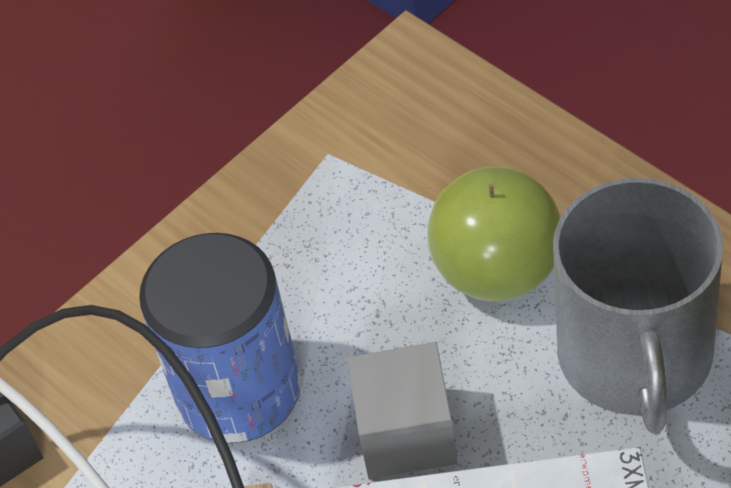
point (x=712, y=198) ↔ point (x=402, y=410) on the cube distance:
1055mm
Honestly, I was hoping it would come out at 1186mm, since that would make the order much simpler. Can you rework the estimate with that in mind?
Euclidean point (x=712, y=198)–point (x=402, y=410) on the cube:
1055mm
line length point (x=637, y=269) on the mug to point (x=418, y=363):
150mm
